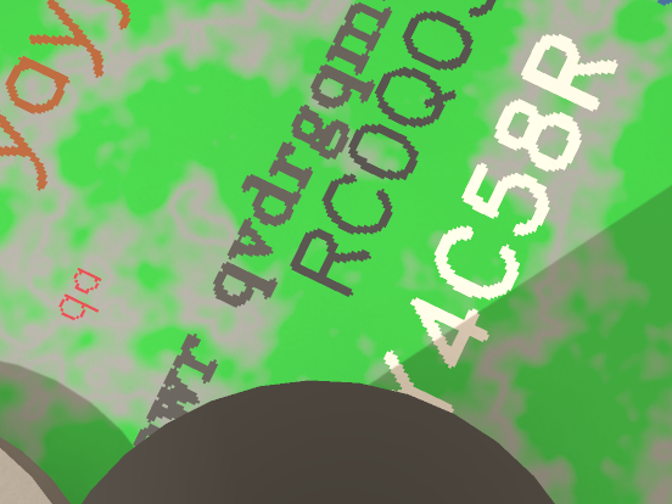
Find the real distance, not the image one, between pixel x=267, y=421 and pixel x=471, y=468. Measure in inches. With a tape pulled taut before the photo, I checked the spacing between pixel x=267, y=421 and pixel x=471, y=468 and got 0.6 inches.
0.6 inches
